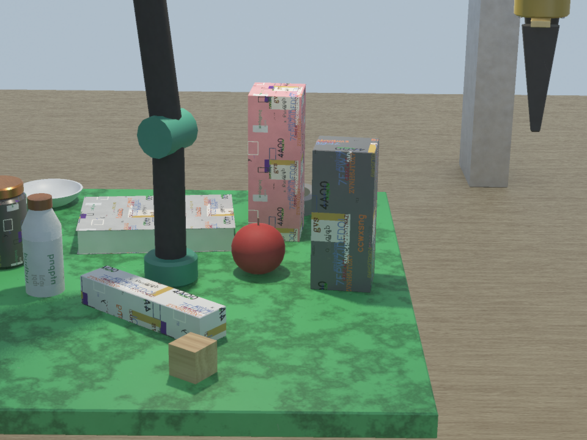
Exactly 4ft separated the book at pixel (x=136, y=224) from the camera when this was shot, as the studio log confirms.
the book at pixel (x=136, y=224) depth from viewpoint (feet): 4
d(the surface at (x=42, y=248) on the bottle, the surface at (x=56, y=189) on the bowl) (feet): 1
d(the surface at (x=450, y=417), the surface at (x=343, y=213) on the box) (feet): 4
